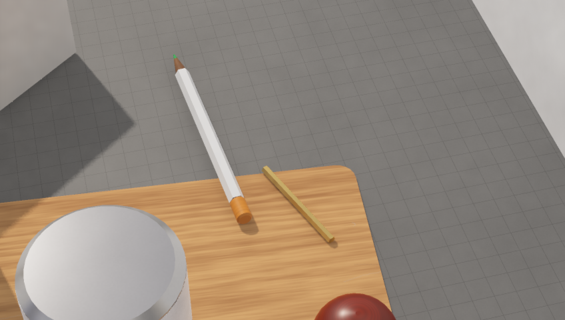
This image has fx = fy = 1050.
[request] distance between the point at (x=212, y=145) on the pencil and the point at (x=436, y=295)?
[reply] roughly 15.4 centimetres
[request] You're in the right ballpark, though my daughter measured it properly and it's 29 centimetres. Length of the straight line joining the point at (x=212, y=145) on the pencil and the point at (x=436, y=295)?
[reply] 29 centimetres
